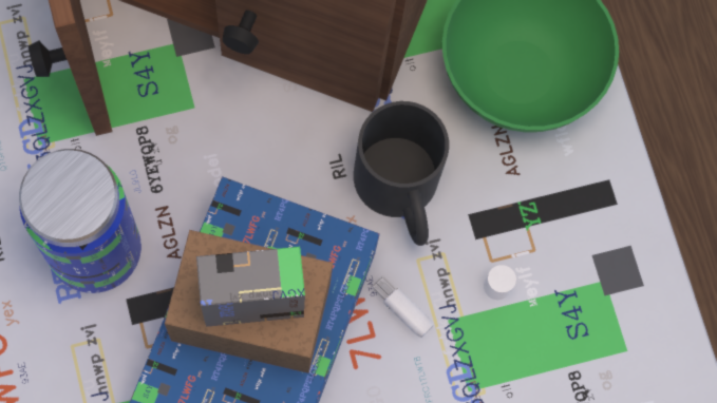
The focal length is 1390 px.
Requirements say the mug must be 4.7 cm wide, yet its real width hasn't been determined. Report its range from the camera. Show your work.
Actual span ~ 6.5 cm
Opposite edges: (355, 159), (438, 179)
Span in pixels = sqrt((438 - 355)**2 + (179 - 159)**2) = 85 px
Distance from the camera = focal length * actual span / span in pixels = 1390 * 6.5 / 85 = 106.3 cm
